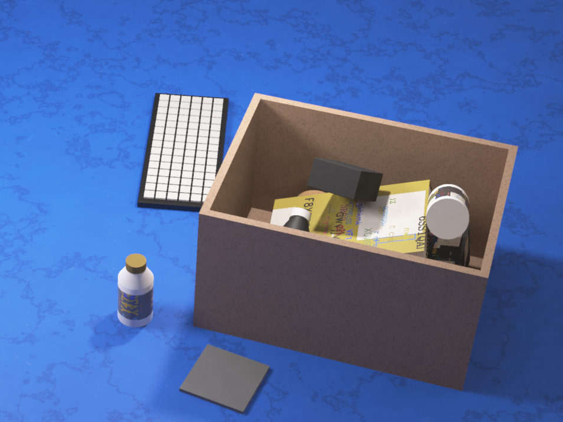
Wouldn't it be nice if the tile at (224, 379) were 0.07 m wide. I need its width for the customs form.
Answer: about 0.1 m
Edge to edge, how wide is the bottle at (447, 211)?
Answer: about 0.06 m
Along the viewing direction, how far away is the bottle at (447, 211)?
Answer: about 2.07 m
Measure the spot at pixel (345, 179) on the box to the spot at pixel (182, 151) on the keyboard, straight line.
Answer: about 0.43 m
